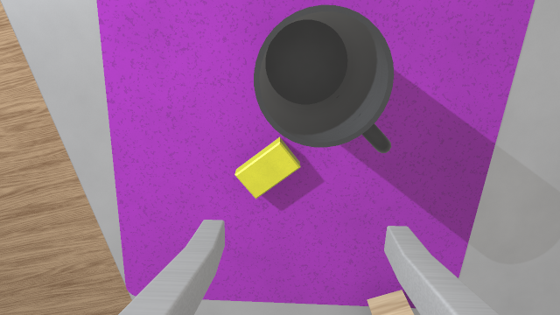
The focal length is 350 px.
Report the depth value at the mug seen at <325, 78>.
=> 29.2 cm
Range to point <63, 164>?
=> 120.9 cm
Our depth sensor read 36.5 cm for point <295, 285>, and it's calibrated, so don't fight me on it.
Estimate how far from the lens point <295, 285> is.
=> 36.5 cm
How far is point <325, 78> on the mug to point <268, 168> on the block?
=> 8.9 cm
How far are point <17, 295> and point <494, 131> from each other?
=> 171.9 cm
